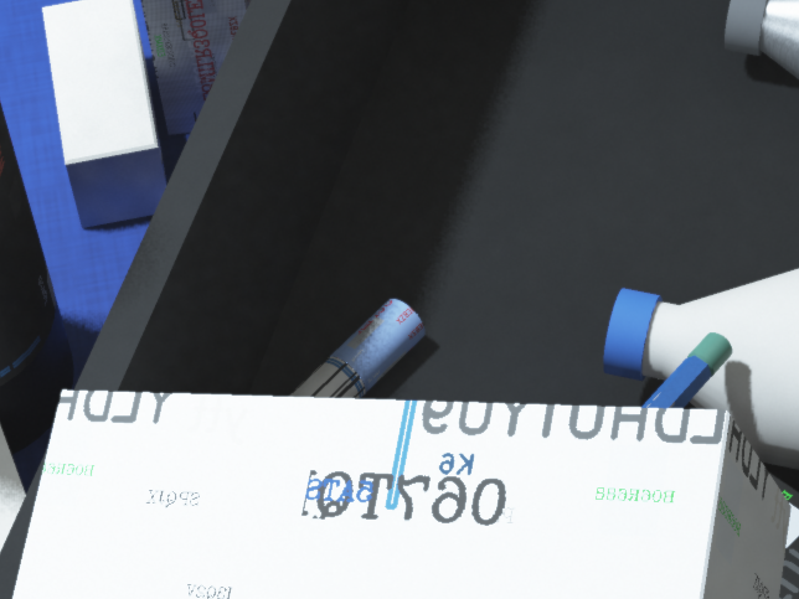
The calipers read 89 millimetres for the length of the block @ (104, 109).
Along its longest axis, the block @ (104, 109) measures 89 millimetres.
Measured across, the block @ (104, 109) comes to 35 millimetres.
